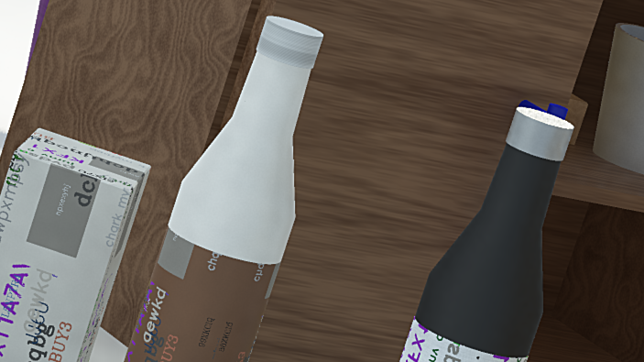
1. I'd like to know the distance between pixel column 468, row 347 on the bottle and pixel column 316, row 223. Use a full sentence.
As the crow flies, pixel column 468, row 347 on the bottle to pixel column 316, row 223 is 0.29 m.
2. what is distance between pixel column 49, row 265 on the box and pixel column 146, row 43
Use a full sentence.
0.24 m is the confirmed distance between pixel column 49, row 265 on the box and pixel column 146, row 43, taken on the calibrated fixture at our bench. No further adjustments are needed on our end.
Going straight from pixel column 49, row 265 on the box to pixel column 146, row 43 covers 0.24 m.
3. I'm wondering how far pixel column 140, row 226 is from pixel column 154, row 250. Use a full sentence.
The Euclidean distance from pixel column 154, row 250 to pixel column 140, row 226 measures 0.02 m.
